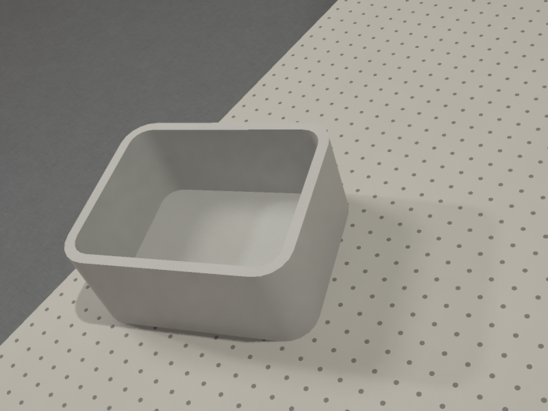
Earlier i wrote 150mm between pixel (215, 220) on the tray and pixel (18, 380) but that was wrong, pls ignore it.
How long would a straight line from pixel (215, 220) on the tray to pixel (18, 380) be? 109mm
